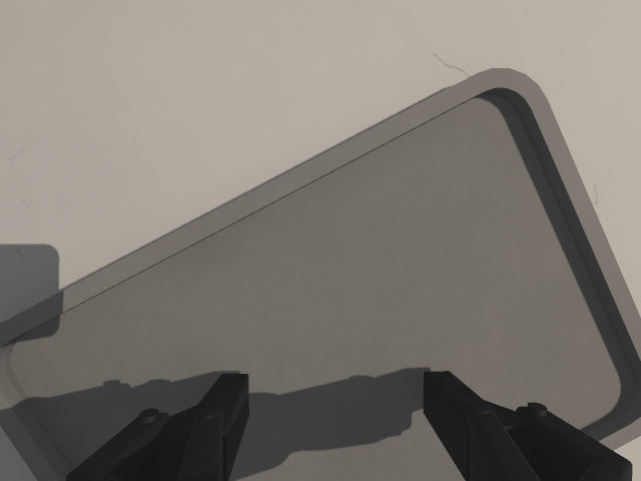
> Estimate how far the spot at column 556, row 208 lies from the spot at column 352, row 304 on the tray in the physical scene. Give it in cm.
8.2 centimetres
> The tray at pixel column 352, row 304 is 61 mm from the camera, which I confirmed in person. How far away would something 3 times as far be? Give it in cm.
18.3 centimetres
